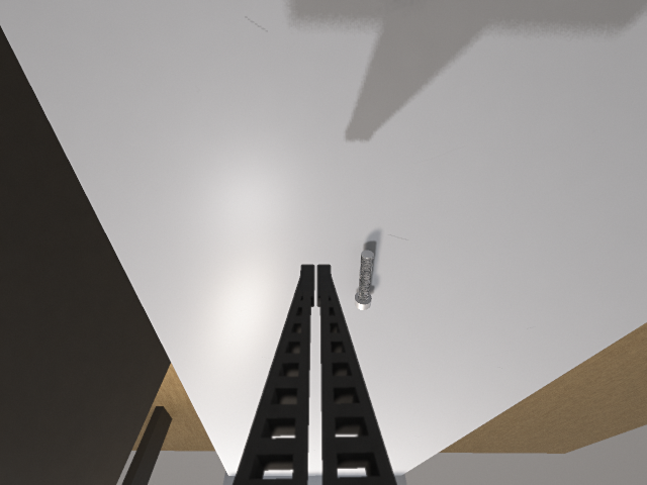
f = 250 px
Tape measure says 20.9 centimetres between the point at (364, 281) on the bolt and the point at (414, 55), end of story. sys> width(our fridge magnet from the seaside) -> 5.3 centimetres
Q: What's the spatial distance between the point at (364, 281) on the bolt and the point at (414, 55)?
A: That's given as 20.9 centimetres.
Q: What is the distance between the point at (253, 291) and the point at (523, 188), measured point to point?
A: It comes to 31 centimetres.
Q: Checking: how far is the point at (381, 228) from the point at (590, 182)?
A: It comes to 19.4 centimetres.
